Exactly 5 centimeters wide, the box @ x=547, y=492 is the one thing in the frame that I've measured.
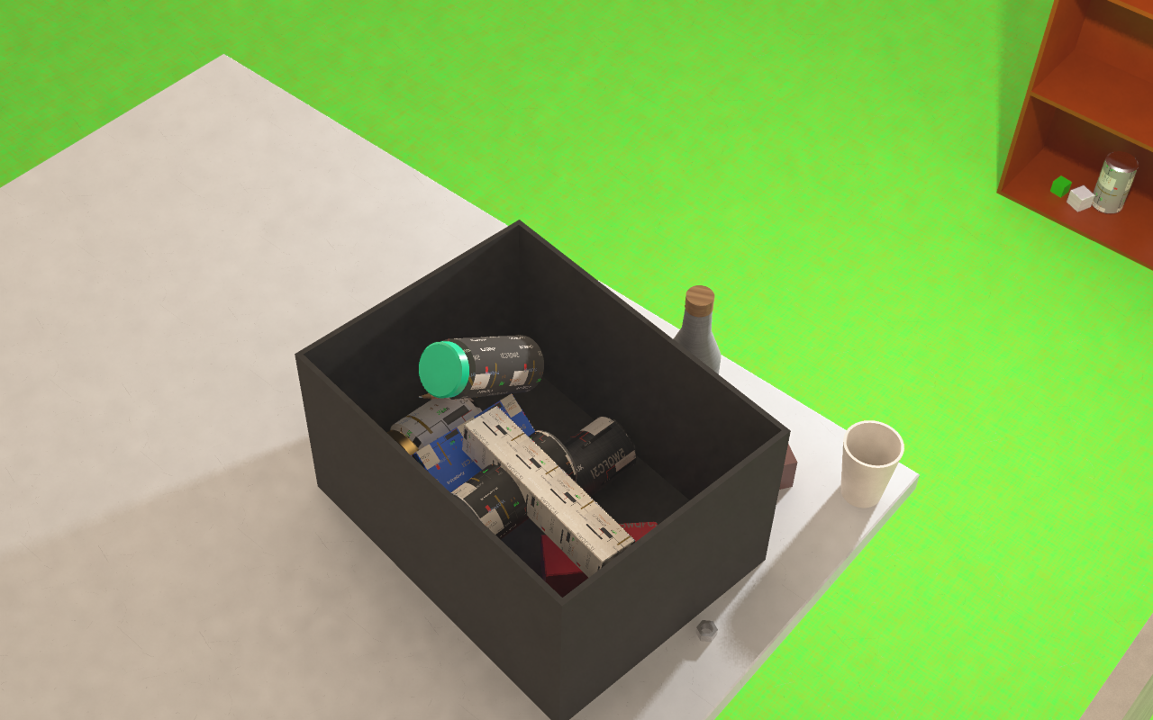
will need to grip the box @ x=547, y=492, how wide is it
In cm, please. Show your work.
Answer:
Real size ≈ 5.0 cm (your figure)
There's nothing to calculate: the width is 5.0 cm.
